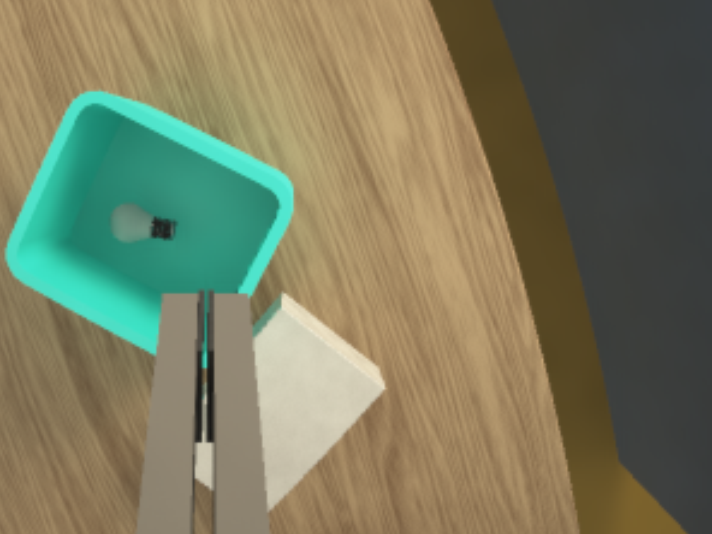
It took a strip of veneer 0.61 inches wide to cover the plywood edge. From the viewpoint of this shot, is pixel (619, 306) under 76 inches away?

Yes.

